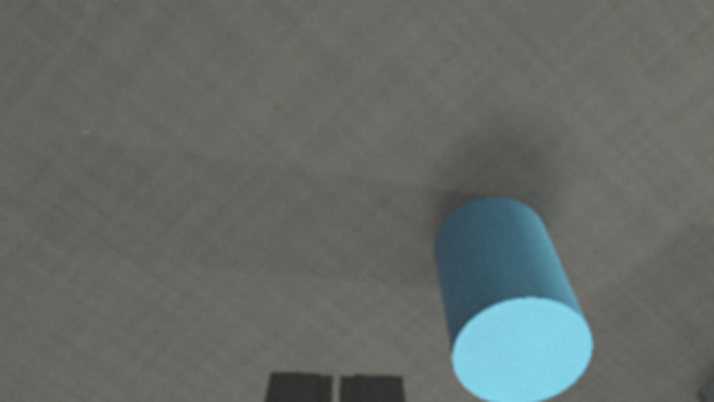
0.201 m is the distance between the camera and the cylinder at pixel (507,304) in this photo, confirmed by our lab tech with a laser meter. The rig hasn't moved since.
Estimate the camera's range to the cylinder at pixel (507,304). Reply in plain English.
No need to estimate: it's 0.201 m.
